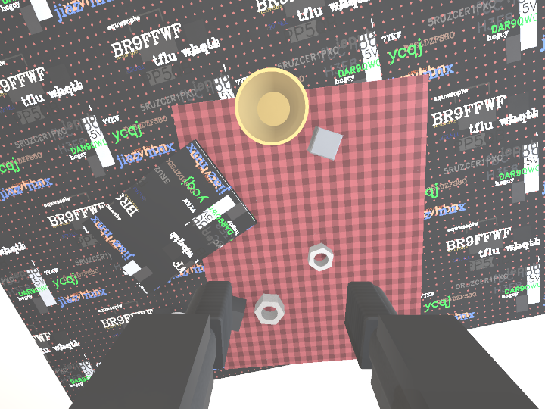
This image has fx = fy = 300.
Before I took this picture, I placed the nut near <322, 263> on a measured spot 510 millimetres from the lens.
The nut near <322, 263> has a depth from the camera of 510 millimetres.
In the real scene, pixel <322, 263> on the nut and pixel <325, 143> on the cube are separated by 205 millimetres, point to point.
